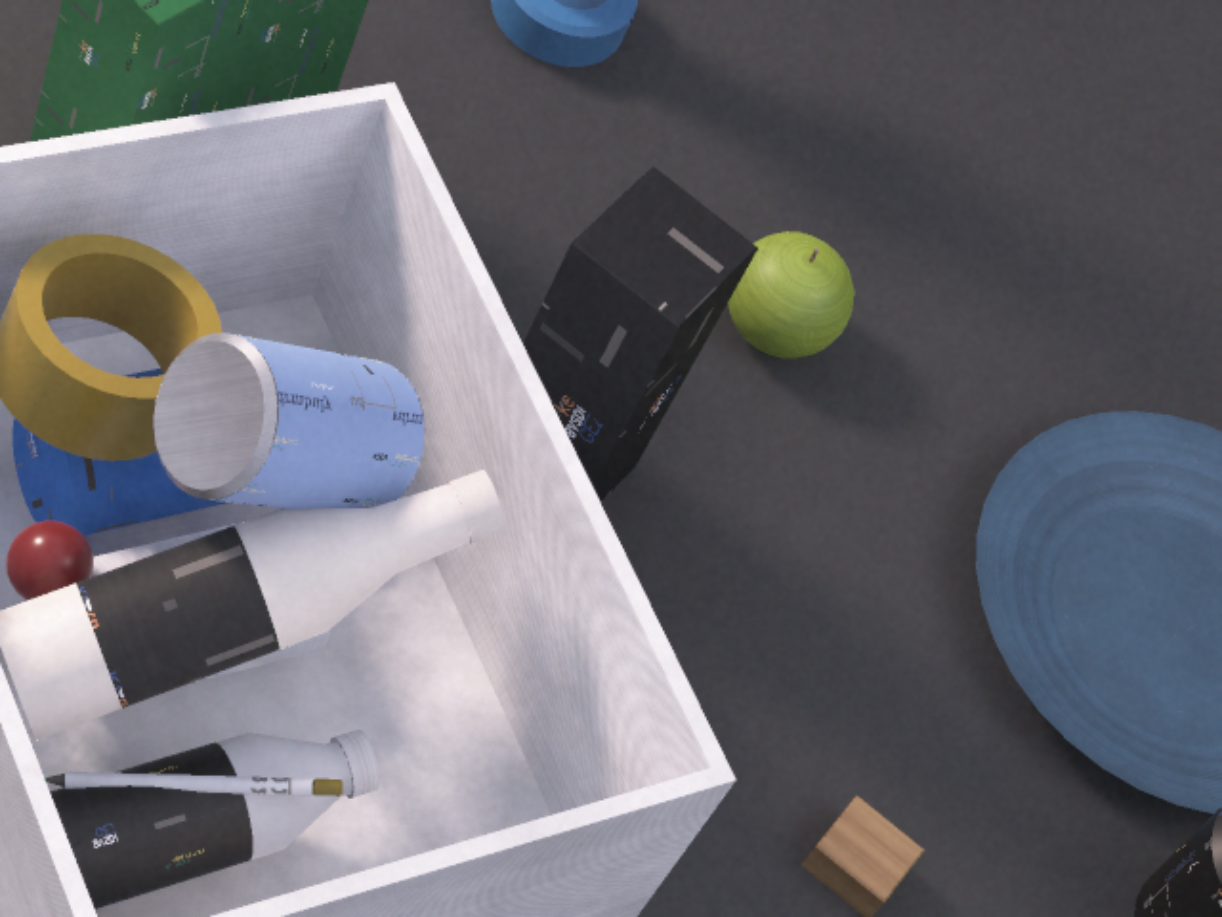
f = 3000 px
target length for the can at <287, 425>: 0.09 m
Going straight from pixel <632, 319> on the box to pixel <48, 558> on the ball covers 0.3 m.
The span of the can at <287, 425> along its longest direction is 0.13 m.
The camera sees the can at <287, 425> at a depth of 1.31 m.
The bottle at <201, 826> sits 1.36 m from the camera.
